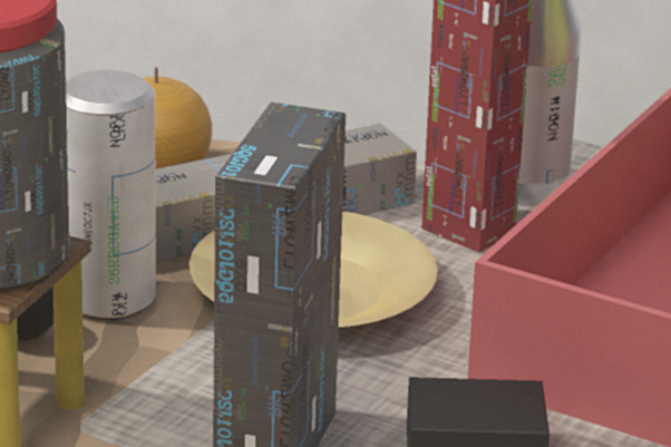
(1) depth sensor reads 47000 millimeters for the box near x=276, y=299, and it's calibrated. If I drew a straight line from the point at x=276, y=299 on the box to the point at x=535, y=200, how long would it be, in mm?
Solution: I'd say 382 millimeters.
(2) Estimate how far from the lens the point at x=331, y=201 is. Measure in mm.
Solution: It's about 1232 millimeters away.
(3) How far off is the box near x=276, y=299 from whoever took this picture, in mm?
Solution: I think there's been a mix-up: it looks like 1188 millimeters, not 47000 millimeters.
